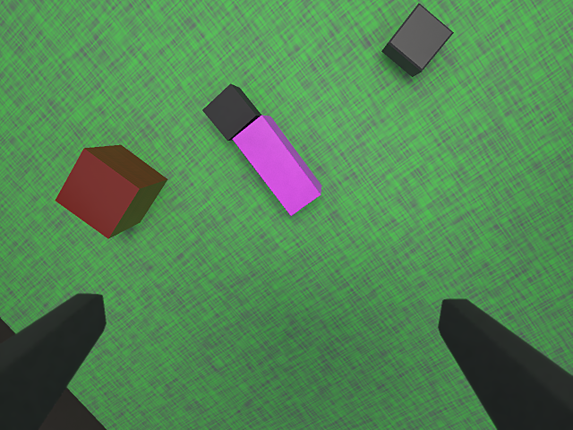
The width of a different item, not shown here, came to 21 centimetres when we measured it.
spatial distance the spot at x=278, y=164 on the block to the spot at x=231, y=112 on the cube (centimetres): 6.3
